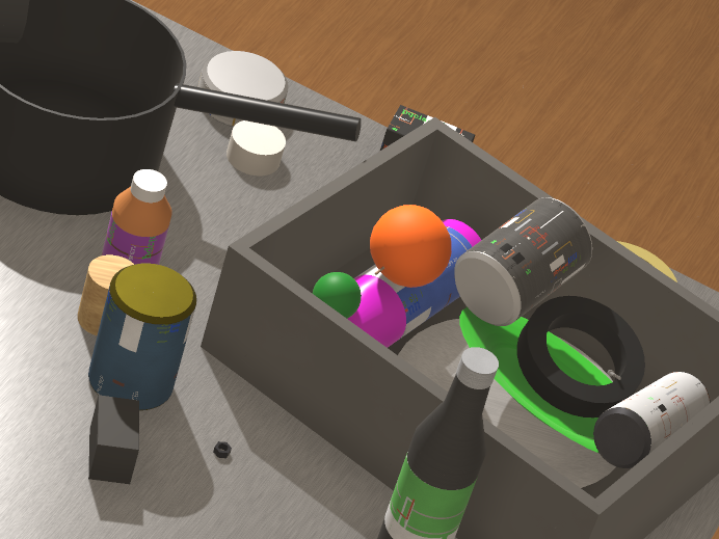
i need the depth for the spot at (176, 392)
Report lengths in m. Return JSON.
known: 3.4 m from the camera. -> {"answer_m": 3.4}
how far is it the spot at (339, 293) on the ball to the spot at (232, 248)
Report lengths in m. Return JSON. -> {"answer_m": 0.14}
